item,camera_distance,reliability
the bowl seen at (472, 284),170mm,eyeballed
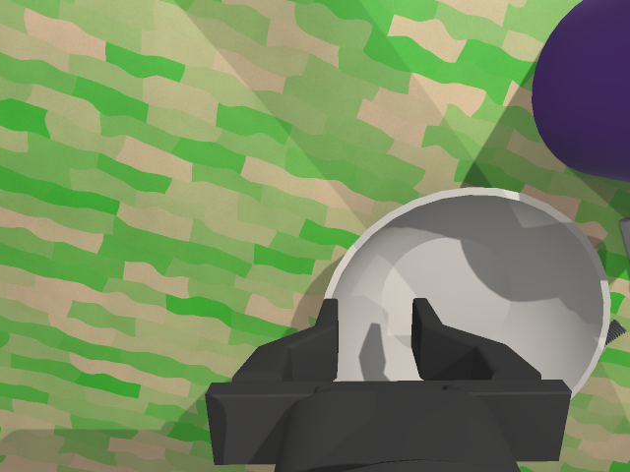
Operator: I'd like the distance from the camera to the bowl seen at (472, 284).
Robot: 187mm.
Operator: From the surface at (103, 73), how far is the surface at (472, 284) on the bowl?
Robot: 195mm.
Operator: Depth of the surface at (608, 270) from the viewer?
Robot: 183mm.
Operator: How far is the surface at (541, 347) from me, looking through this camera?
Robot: 179mm.
